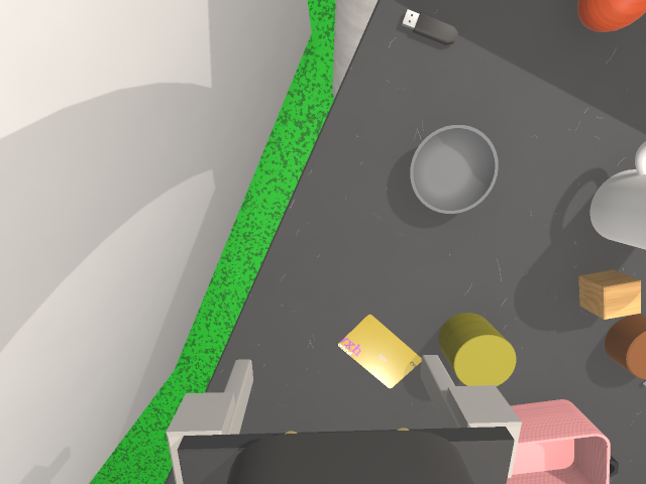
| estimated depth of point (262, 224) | 41 inches |
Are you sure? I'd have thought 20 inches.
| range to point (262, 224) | 41 inches |
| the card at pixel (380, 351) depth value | 15.1 inches |
